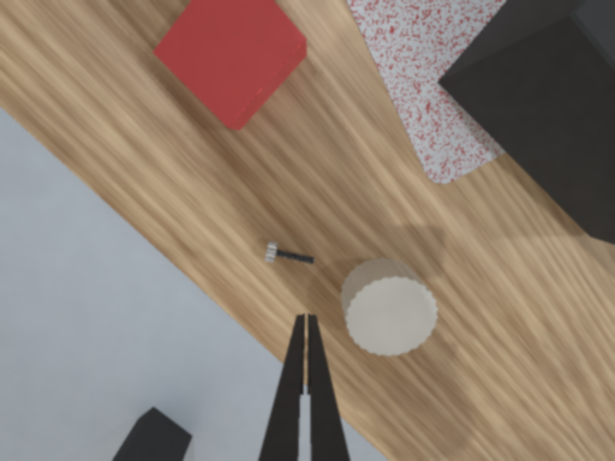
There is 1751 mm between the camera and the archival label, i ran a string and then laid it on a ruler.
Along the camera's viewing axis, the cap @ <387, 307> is 174 mm out.
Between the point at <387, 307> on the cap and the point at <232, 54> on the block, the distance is 166 mm.
